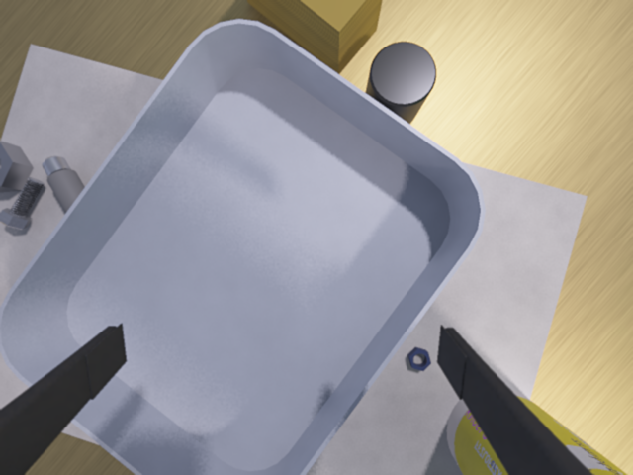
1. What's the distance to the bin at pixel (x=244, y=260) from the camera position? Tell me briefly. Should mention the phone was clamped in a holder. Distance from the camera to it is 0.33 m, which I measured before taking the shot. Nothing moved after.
It's 0.33 m away.
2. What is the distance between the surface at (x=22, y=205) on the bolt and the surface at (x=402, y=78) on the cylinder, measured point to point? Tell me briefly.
Straight line: 0.356 m.
